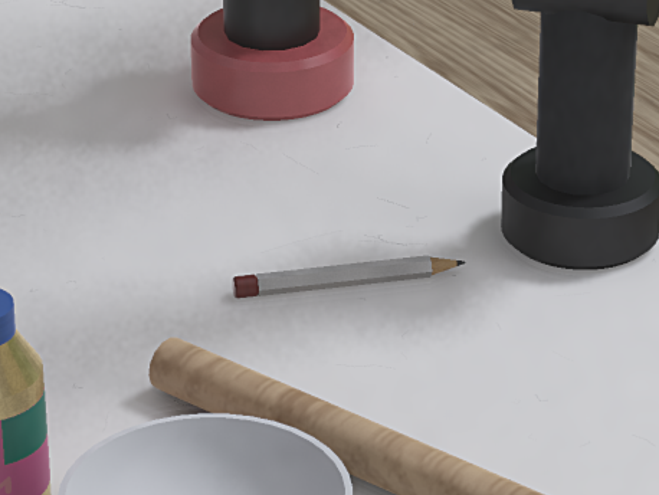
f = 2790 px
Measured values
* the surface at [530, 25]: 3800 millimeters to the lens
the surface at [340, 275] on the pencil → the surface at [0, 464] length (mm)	298
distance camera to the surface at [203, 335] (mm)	1554
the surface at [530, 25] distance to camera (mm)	3800
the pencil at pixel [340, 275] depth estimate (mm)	1593
